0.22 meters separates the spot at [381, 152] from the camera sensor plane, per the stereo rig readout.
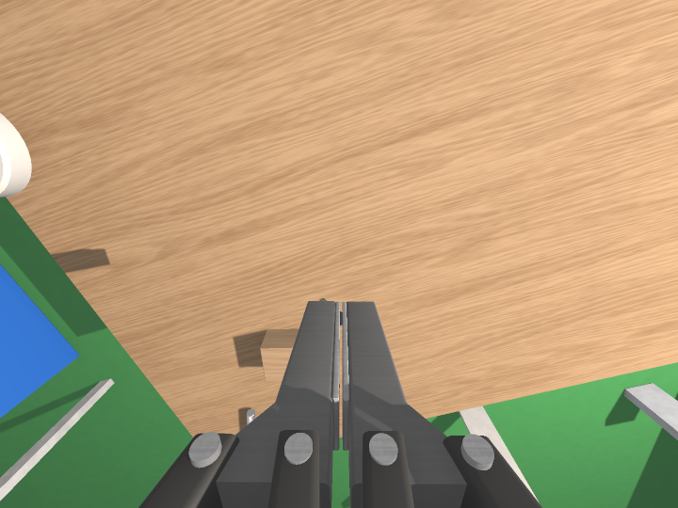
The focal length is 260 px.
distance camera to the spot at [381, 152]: 0.22 meters
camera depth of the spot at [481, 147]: 0.22 meters
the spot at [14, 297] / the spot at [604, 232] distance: 1.87 meters
